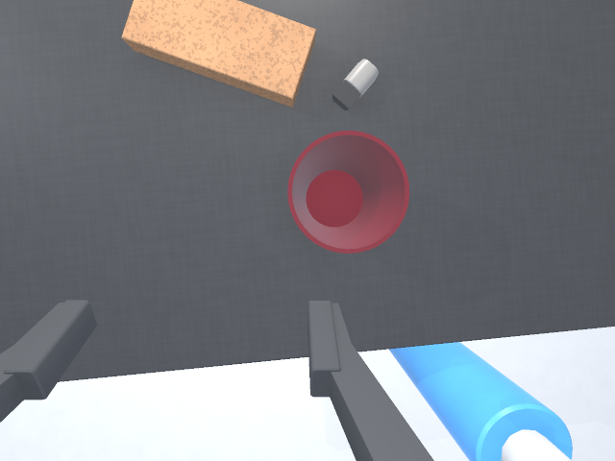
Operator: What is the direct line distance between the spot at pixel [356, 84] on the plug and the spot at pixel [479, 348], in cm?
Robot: approx 124.7 cm
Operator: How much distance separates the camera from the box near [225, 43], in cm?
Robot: It's roughly 29.3 cm from the lens.
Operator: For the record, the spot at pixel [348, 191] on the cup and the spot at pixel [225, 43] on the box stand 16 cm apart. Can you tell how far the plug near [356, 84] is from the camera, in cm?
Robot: The camera is 30.6 cm from the plug near [356, 84].
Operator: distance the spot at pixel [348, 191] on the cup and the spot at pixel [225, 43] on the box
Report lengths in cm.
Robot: The stated value is 16 cm.
